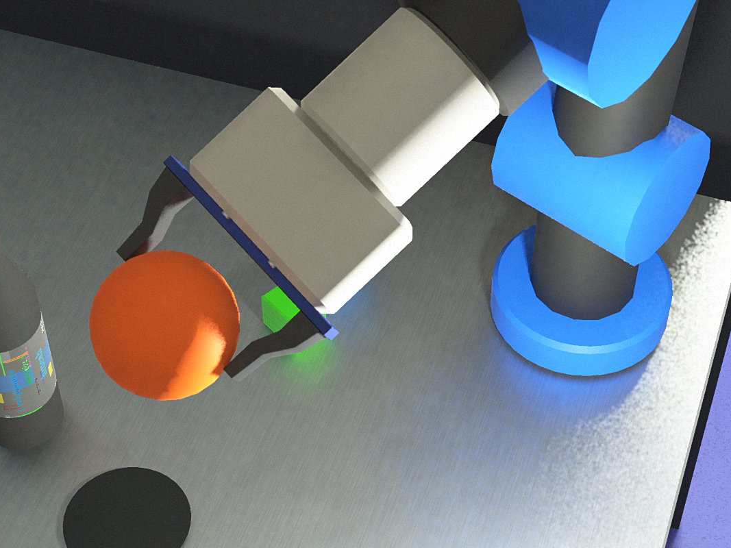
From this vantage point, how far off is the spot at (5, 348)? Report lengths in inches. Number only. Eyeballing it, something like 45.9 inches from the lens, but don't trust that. 45.1
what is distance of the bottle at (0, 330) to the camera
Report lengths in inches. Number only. 44.5
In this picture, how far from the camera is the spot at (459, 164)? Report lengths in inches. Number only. 56.1
